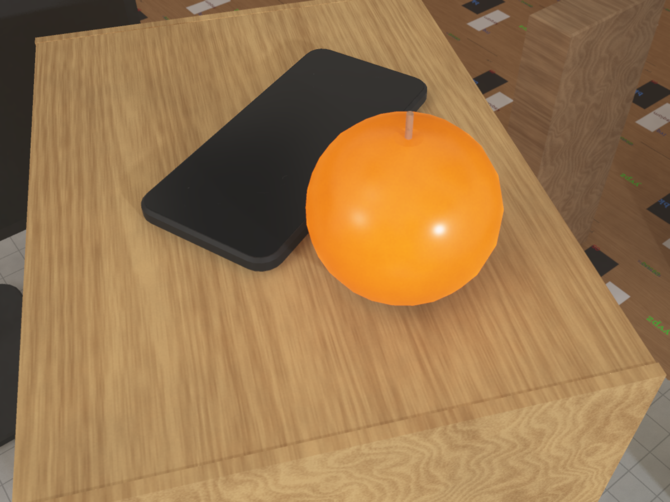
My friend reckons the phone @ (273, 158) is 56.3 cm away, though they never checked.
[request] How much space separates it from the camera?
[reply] 34.7 cm.
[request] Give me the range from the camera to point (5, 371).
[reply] 65.4 cm.
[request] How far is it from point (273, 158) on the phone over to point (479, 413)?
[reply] 15.2 cm.
